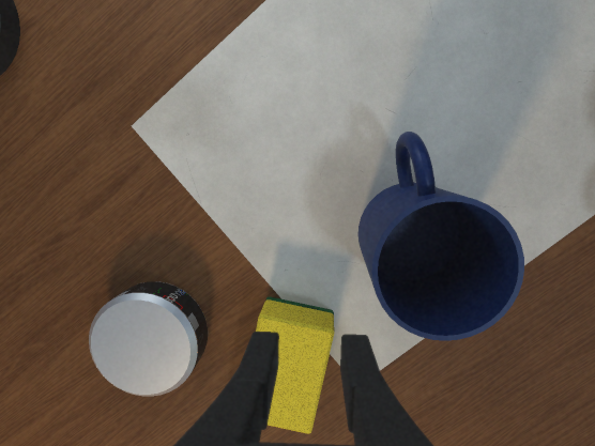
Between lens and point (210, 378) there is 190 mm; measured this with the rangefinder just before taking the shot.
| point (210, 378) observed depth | 190 mm |
